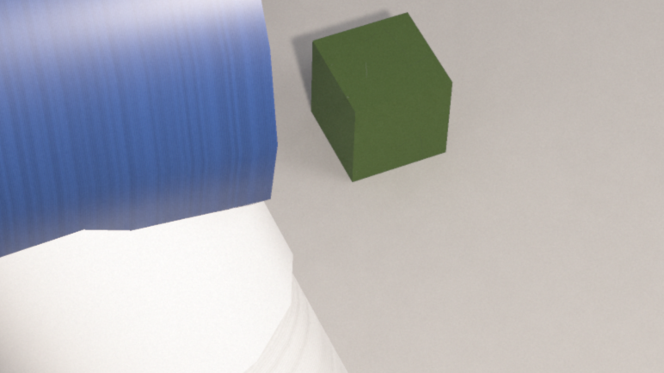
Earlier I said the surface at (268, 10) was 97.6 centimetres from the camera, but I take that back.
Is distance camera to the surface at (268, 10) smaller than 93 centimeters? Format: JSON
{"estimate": true}

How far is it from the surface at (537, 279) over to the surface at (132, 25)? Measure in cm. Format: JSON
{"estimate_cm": 41.8}

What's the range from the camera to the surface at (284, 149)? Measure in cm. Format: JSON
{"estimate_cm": 76}

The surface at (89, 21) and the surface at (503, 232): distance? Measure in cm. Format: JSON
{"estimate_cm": 43}

